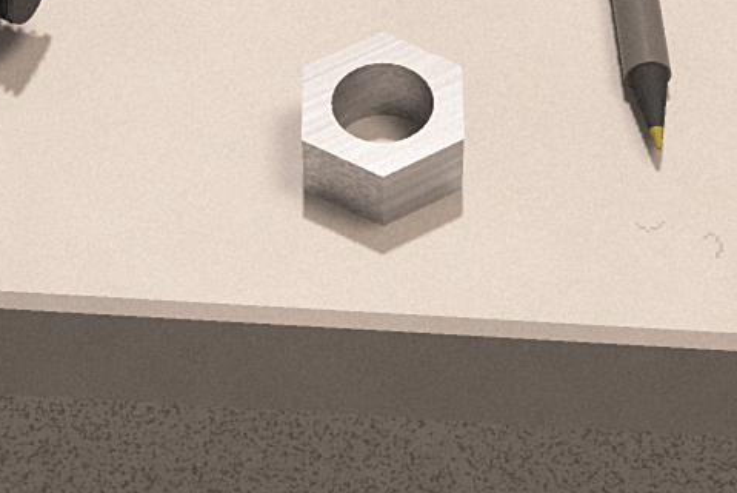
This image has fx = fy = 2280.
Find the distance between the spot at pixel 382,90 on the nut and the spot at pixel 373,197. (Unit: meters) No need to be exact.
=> 0.02 metres.
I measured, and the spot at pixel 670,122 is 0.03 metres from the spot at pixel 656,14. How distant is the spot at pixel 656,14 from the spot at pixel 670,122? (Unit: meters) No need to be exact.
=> 0.03 metres.
